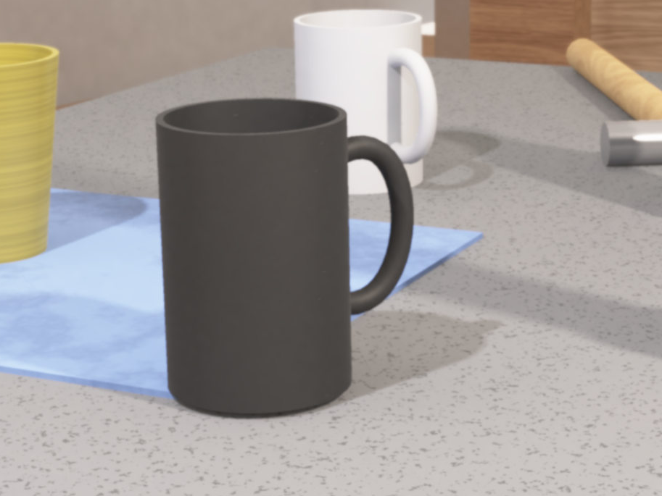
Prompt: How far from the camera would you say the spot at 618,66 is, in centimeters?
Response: 132.1

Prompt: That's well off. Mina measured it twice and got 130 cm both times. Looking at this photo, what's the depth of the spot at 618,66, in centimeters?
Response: 130

